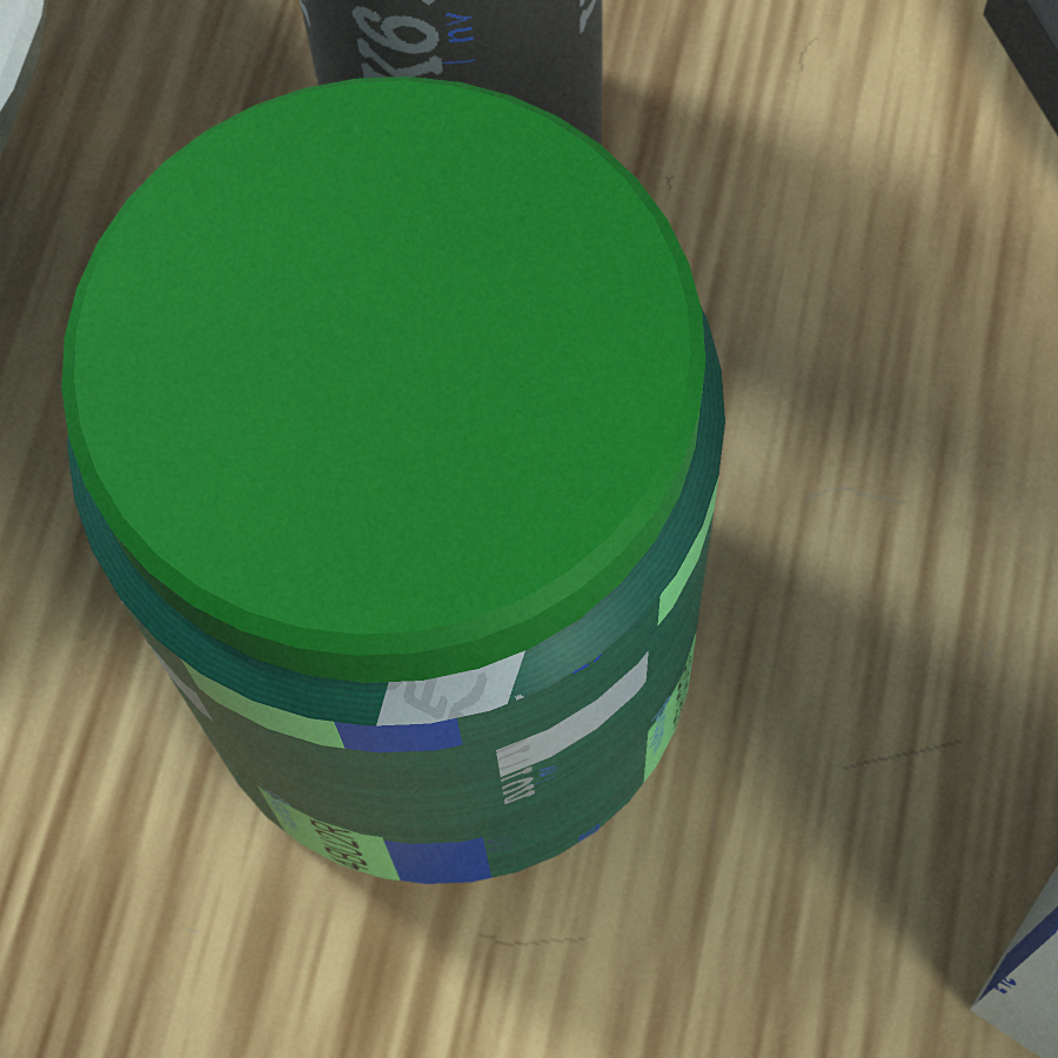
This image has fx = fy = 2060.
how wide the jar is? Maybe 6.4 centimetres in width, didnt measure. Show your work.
Depth ≈ 26.4 cm
Edge pixels: (148, 641), (696, 293)
Size in the image = sqrt((696 - 148)^2 + (641 - 293)^2) = 649 px
Physical size = depth * size in the image / focal length = 26.4 * 649 / 2060 = 8.3 cm
